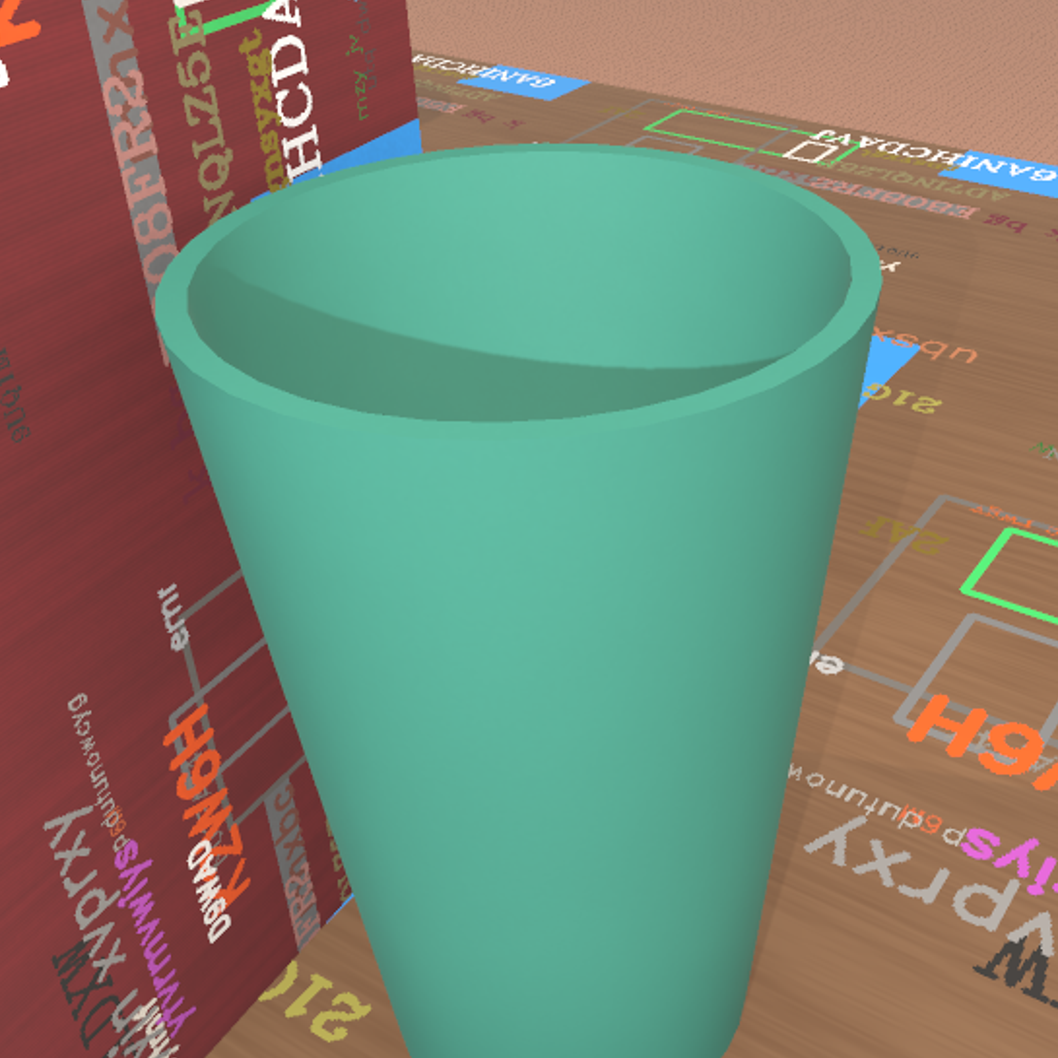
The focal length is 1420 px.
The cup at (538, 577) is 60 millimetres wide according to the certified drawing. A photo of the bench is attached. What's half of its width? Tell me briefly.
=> Going by the figure you gave, it's 30 millimetres.
